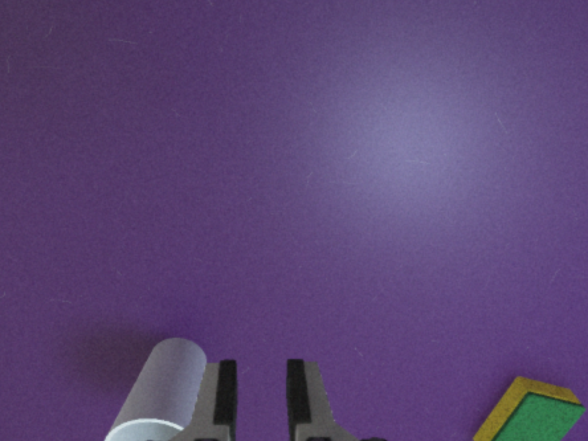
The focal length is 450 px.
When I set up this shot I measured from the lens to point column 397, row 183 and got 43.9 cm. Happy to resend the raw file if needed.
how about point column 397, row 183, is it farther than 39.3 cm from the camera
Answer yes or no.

yes

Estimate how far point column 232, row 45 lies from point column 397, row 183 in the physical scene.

19.6 cm

